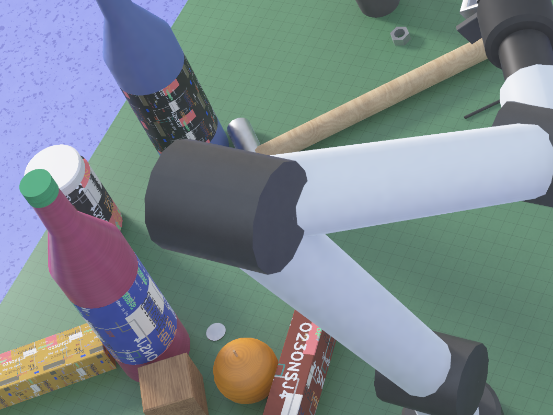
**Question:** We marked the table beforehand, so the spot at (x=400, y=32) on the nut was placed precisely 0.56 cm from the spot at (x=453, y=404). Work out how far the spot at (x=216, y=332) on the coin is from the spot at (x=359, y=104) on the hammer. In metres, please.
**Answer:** roughly 0.294 m

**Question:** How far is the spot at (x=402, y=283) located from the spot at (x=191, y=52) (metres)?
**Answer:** roughly 0.435 m

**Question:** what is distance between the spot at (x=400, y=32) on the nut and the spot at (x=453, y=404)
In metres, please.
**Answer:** It looks closer to 0.56 m, so I'd double-check that 0.56 cm.

